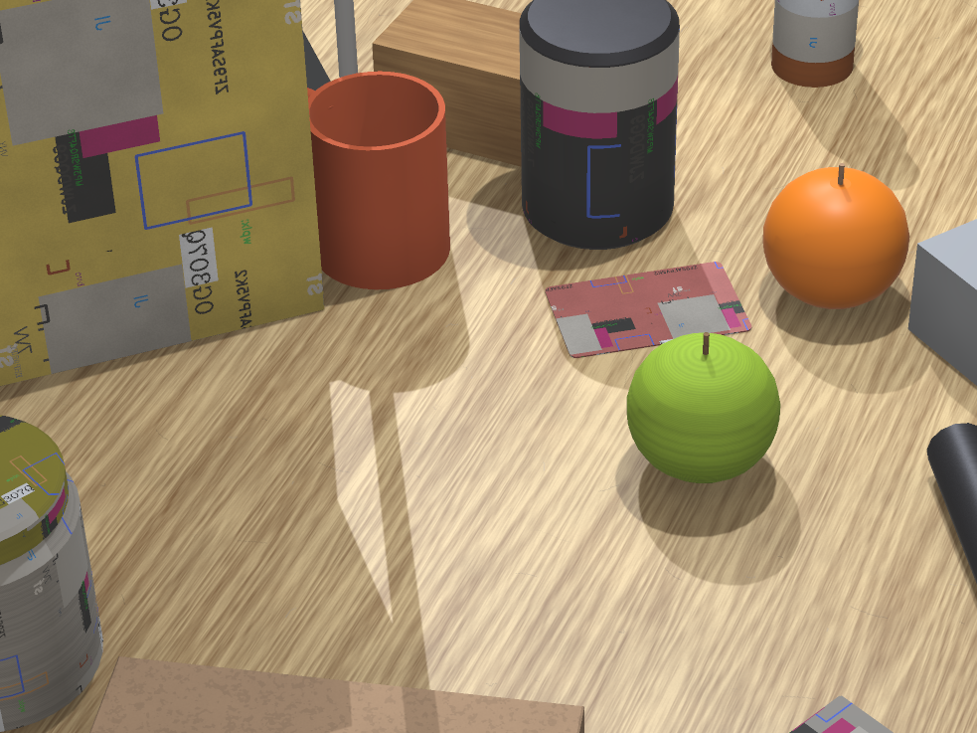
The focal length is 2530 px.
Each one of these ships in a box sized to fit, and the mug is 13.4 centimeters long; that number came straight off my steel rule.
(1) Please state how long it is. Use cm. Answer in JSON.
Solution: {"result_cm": 13.4}
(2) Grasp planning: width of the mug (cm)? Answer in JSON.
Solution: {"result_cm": 8}
